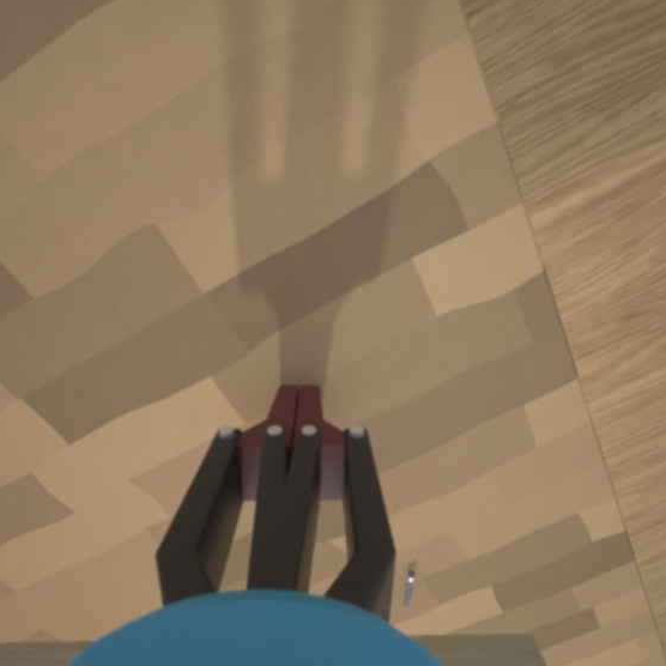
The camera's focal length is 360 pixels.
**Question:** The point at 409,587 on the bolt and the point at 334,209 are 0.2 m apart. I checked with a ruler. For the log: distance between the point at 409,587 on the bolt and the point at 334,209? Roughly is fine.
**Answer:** Going straight from the point at 409,587 on the bolt to the point at 334,209 covers 0.2 m.

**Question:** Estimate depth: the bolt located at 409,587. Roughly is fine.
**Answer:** The camera is separated from the bolt located at 409,587 by 0.2 m.

